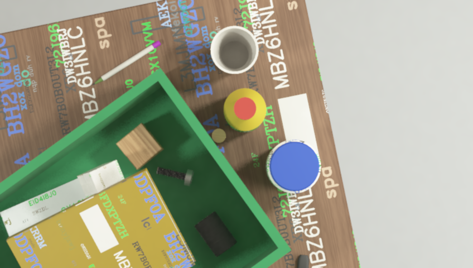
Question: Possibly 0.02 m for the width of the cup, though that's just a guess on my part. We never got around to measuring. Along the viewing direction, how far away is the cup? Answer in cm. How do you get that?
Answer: Actual size ≈ 6.4 cm
Edge pixels: (211, 49), (257, 49)
Apparent size = 257 - 211 = 46 px
Focal length ≈ 1400 px
Depth = focal length · actual size / apparent size = 1400 · 6.4 / 46 = 194.8 cm
